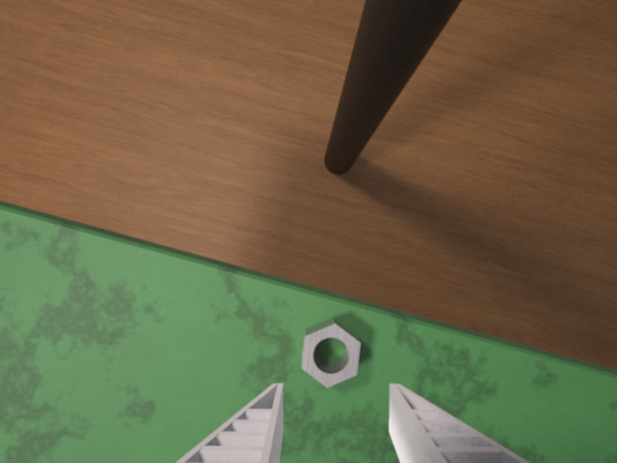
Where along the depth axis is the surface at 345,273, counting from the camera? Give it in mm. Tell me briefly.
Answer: The surface at 345,273 is at a depth of 1093 mm.
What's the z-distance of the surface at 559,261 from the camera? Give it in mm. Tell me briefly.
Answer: The scene depth at the surface at 559,261 is 1104 mm.
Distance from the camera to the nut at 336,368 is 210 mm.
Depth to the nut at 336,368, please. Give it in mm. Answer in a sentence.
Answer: Seen from the camera, the nut at 336,368 lies at a depth of 210 mm.
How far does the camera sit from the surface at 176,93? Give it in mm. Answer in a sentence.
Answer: The camera is separated from the surface at 176,93 by 1095 mm.
